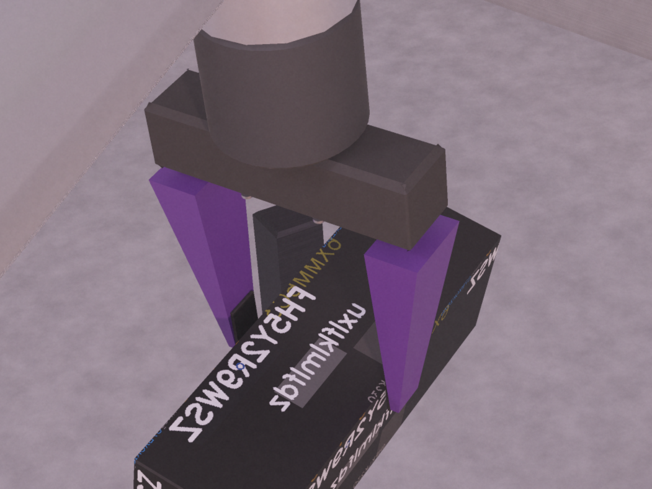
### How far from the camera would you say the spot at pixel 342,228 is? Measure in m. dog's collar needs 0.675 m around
The spot at pixel 342,228 sits about 0.725 m away.

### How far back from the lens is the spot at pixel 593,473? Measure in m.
Somewhere near 2.291 m.

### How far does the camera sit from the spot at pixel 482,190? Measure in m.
That's 2.973 m.

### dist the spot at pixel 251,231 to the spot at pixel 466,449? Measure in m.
The distance is about 0.724 m.

